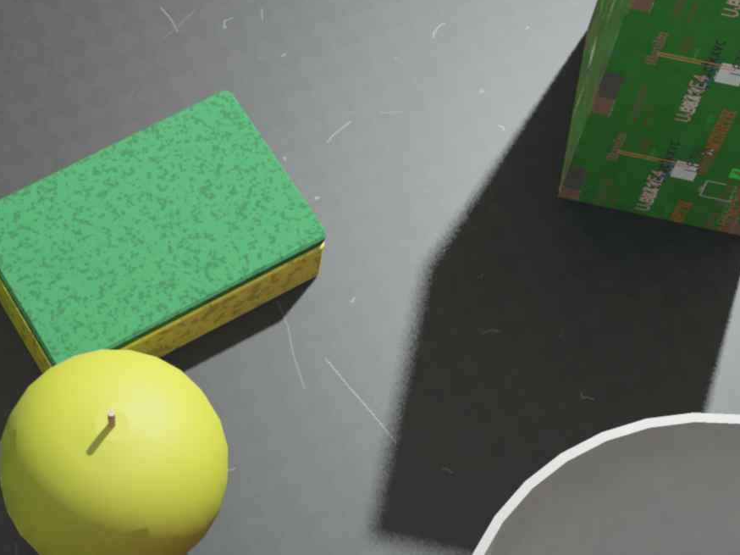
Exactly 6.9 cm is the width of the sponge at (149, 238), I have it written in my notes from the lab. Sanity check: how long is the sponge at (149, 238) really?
It's 10.2 cm long.
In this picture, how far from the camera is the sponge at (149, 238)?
The depth is 66.3 cm.
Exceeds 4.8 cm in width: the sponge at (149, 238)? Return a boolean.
True
